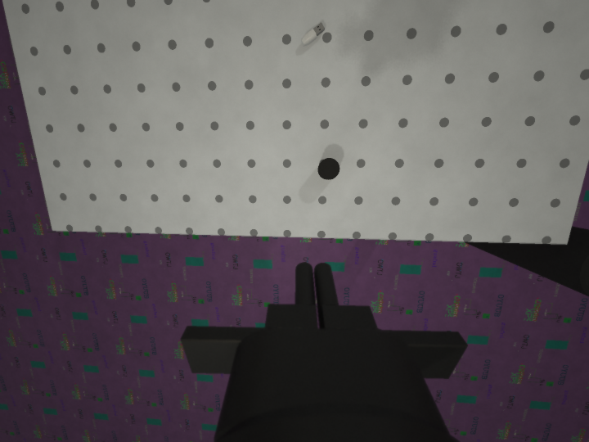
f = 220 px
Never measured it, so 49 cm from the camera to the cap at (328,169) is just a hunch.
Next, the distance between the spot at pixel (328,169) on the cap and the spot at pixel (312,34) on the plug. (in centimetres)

16.3 centimeters

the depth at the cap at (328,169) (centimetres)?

28.5 centimeters

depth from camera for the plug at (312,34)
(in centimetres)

27.1 centimeters

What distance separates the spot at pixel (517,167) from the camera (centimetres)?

29 centimeters

